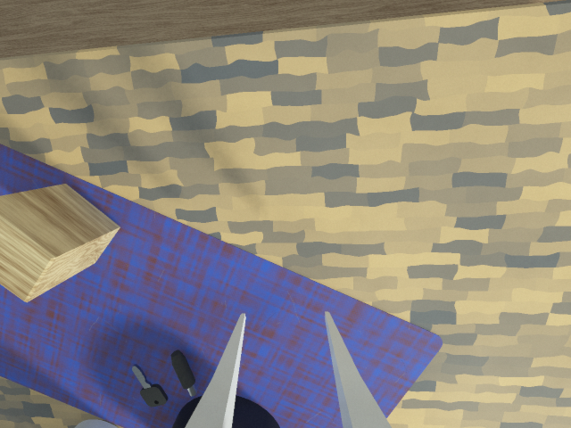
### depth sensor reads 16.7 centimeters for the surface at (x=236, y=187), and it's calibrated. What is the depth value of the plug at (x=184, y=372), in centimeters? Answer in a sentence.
Relative to the camera, the plug at (x=184, y=372) sits at a depth of 20 centimeters.

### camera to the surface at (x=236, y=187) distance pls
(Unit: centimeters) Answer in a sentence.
Relative to the camera, the surface at (x=236, y=187) sits at a depth of 16.7 centimeters.

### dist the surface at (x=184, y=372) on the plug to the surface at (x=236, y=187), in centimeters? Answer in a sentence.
Measured point to point, the surface at (x=184, y=372) on the plug and the surface at (x=236, y=187) are 14.5 centimeters apart.

